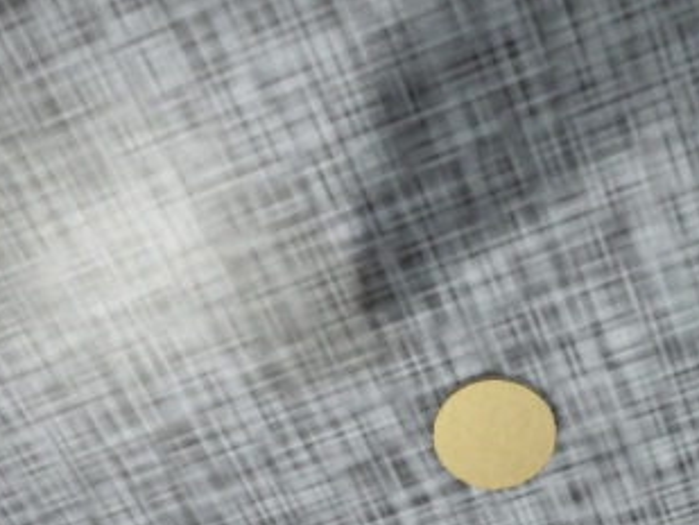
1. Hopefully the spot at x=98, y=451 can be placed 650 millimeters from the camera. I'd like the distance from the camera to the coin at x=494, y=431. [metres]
0.198
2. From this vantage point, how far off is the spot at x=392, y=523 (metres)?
0.209
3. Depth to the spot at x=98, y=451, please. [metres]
0.21
